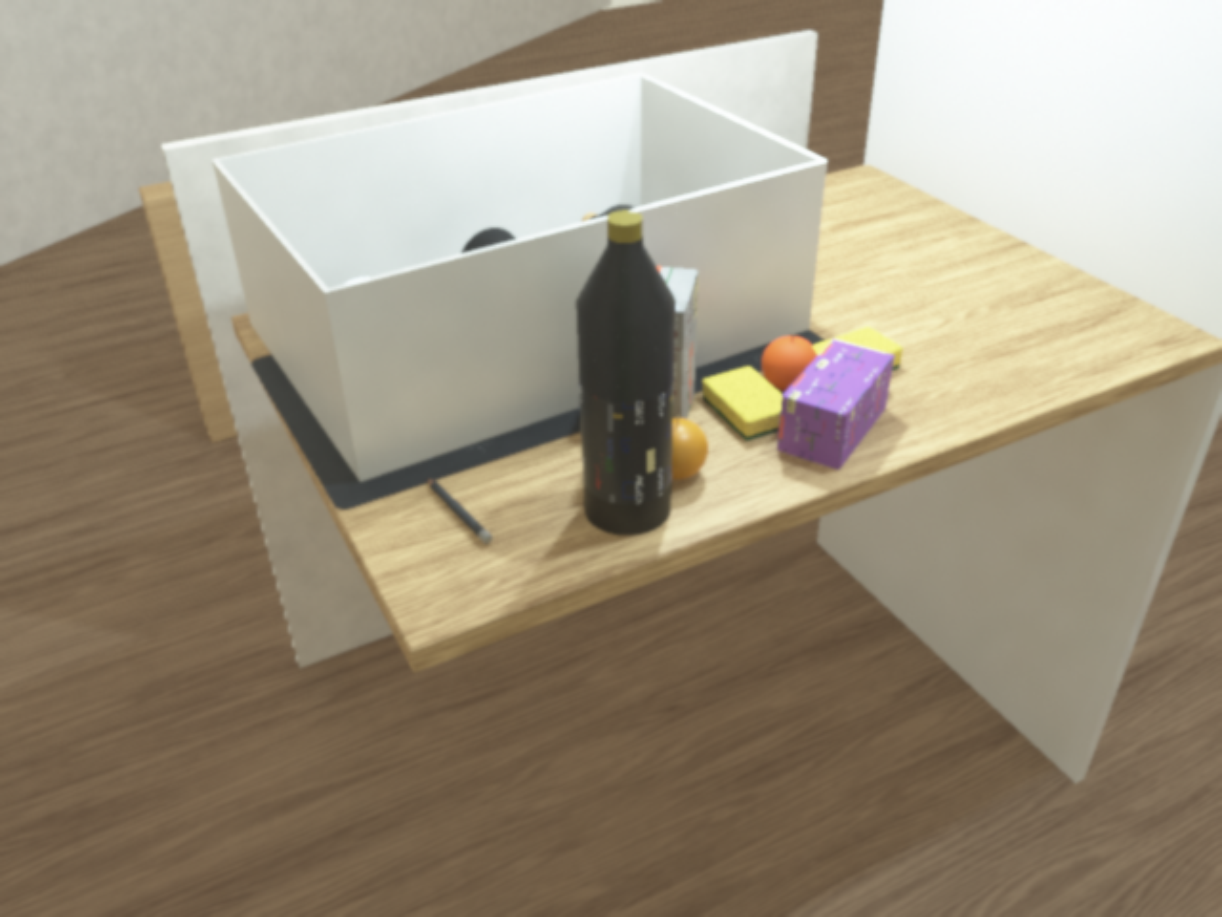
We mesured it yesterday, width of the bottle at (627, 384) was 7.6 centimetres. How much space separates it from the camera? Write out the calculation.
Real size = 7.6 cm (from the question)
Opposite edges: (579, 373), (673, 373)
Apparent size = 673 − 579 = 94 px
Focal length ≈ 1090 px
Depth = focal length × real size / apparent size = 1090 × 7.6 / 94 = 88.1 cm
